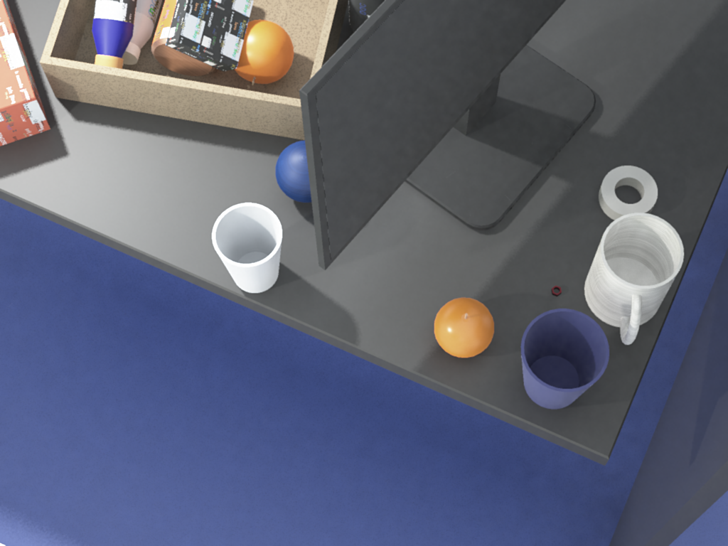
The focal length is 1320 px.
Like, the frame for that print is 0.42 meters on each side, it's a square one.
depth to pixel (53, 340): 2.13 meters
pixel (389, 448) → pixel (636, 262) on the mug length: 0.76 meters
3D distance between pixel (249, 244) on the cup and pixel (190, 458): 0.74 meters
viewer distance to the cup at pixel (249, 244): 1.4 meters
